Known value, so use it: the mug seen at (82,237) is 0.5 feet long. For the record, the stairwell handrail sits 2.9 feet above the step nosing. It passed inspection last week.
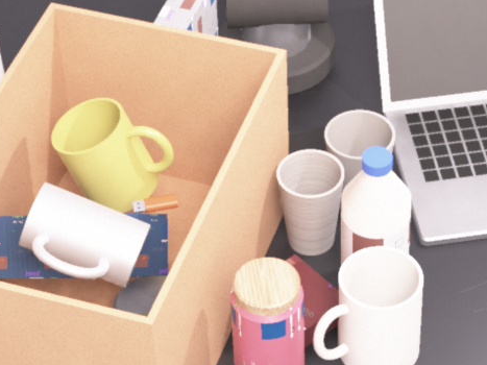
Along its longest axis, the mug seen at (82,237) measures 0.5 feet.
